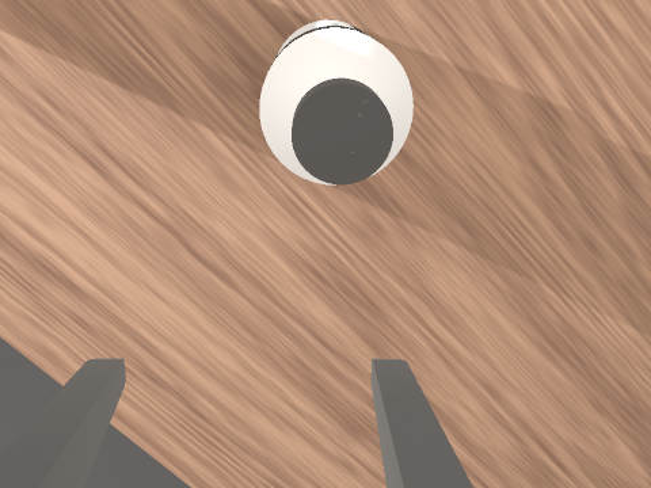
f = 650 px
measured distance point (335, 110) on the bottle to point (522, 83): 6.9 inches.
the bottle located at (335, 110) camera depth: 7.4 inches.
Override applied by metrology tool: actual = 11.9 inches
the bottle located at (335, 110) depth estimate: 11.9 inches.
